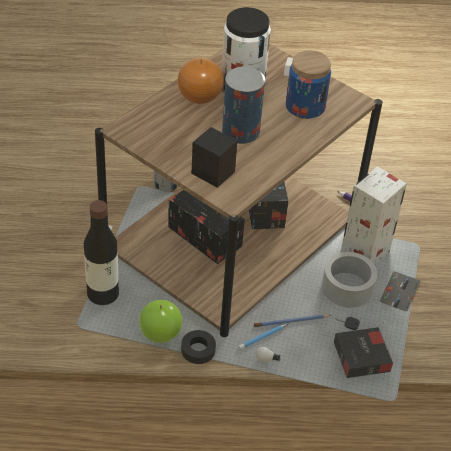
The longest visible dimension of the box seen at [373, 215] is 17 cm.
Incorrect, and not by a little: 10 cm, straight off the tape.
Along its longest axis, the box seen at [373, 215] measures 10 cm.
